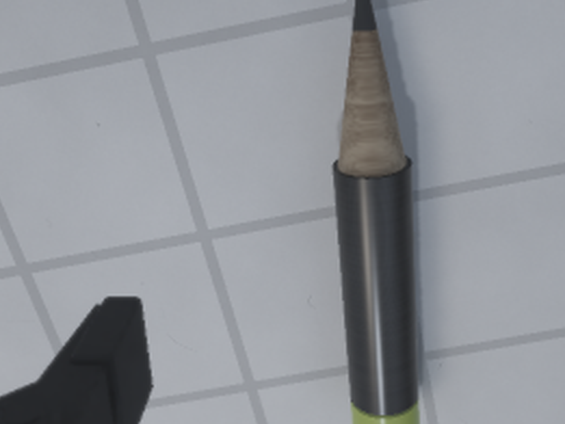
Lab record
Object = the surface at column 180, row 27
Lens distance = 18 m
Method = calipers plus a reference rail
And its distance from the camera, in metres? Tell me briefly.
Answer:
Roughly 0.174 m. The 18 m figure must have the wrong number or unit.
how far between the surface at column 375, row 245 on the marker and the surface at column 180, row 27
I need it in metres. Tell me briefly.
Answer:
Somewhere around 0.068 m.
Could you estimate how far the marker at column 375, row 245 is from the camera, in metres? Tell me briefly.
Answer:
Around 0.174 m.
